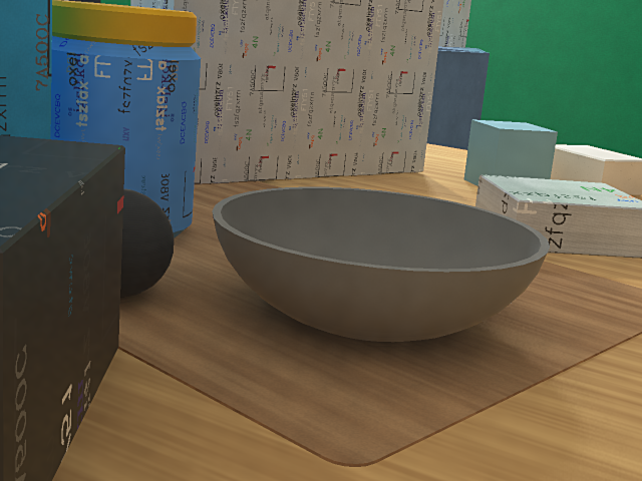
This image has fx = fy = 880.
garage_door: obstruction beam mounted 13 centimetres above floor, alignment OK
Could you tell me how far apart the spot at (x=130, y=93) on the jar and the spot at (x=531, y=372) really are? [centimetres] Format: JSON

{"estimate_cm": 20}

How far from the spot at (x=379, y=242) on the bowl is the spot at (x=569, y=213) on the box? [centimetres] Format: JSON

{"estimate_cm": 13}

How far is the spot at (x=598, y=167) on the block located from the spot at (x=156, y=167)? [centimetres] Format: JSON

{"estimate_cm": 36}

